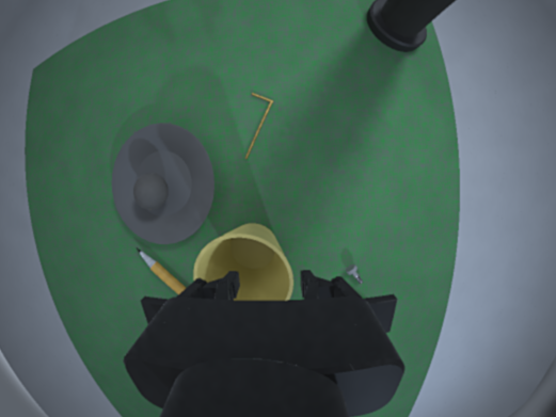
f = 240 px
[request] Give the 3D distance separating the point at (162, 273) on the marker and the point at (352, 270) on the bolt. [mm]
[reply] Approximately 241 mm.
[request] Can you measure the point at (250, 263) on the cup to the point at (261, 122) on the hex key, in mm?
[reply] Around 169 mm, point to point.
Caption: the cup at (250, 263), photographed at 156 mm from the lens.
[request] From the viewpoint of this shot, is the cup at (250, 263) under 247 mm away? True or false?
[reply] true
